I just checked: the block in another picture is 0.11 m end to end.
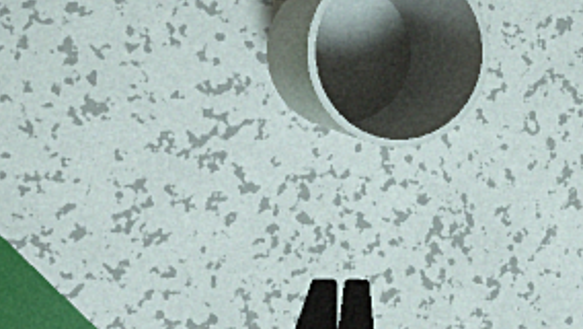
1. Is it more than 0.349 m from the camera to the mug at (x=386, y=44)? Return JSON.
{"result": true}
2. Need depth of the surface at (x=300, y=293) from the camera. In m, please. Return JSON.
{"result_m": 0.444}
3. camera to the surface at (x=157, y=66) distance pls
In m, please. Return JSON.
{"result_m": 0.418}
